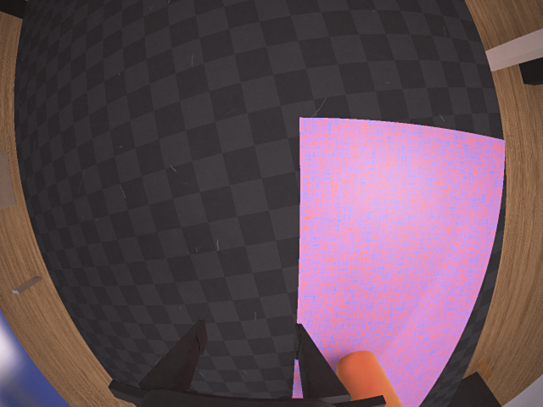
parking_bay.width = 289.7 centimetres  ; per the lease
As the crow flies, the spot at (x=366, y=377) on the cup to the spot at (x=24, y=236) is 245.4 centimetres.
